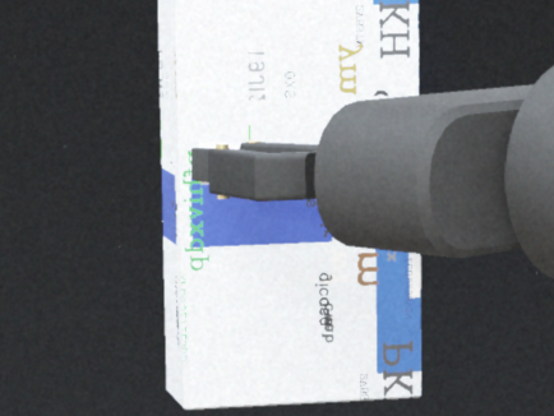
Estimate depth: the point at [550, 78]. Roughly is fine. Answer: About 81 cm
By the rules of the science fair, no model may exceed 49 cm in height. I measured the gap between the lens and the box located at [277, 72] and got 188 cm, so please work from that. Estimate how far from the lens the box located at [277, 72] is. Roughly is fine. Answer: 188 cm
